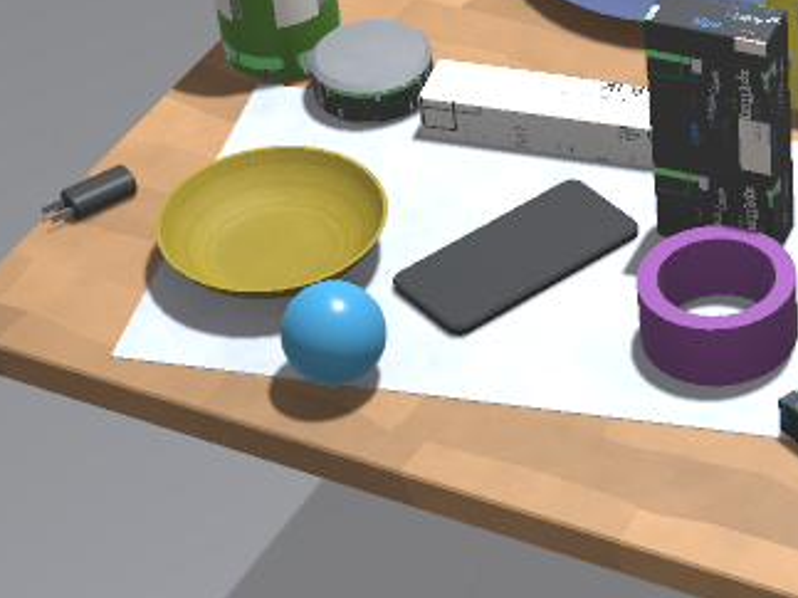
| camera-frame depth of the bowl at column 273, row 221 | 2.3 m. |
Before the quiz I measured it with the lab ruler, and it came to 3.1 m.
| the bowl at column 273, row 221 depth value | 3.1 m. |
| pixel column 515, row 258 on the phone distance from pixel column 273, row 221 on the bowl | 0.2 m. |
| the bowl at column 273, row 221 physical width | 0.2 m. |
